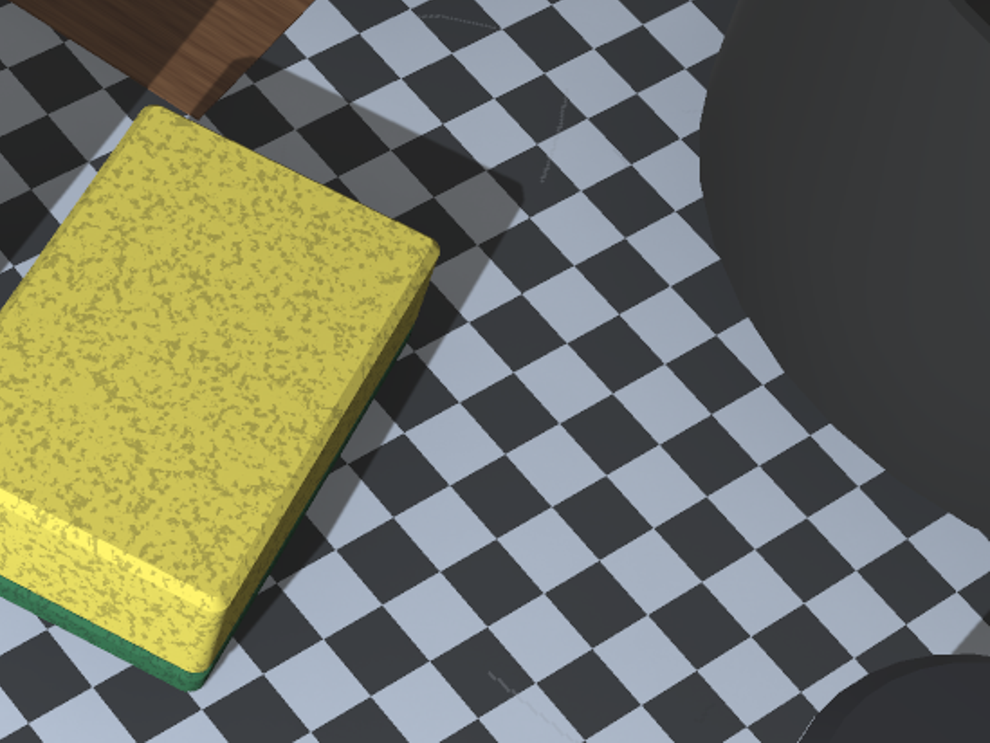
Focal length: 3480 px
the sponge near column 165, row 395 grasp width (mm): 69
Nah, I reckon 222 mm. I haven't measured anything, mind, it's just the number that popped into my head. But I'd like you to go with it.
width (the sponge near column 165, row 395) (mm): 69
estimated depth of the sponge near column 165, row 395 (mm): 656
